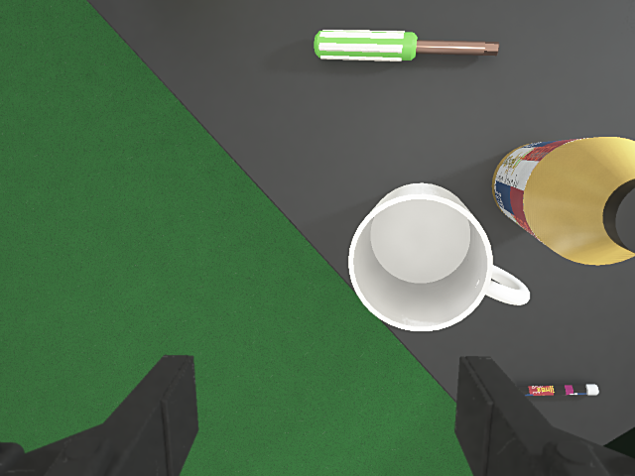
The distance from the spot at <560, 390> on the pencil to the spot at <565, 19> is 11 inches.
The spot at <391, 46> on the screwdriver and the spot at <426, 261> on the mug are 7 inches apart.
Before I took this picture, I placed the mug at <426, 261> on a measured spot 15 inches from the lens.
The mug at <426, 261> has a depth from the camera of 15 inches.
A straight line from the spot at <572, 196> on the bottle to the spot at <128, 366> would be 64 inches long.
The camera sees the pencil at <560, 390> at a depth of 15 inches.
